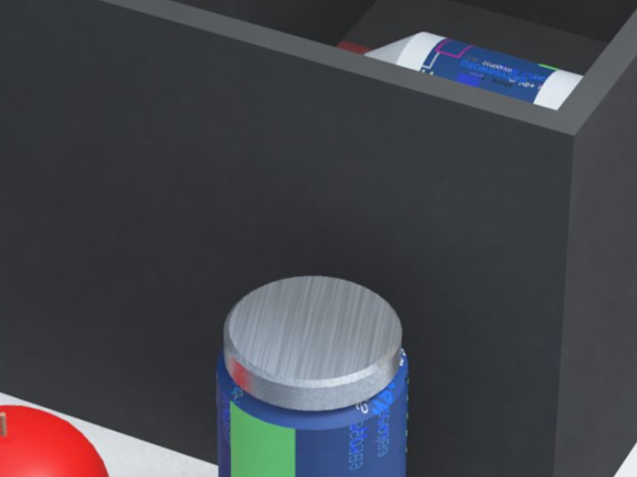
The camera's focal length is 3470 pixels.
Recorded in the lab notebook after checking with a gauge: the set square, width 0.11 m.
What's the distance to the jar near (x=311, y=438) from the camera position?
1.29 m

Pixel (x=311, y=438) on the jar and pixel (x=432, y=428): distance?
0.11 m

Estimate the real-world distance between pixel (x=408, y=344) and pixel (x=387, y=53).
0.27 m

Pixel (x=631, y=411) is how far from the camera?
1.46 m

